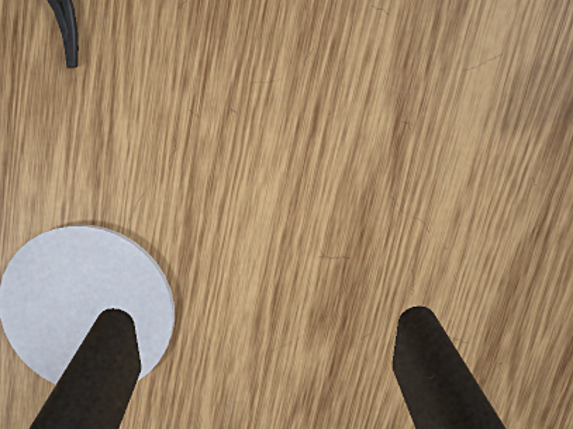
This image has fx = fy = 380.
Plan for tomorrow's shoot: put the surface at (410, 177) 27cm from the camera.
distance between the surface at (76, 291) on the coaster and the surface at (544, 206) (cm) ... 24.2
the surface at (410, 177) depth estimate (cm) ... 19.3
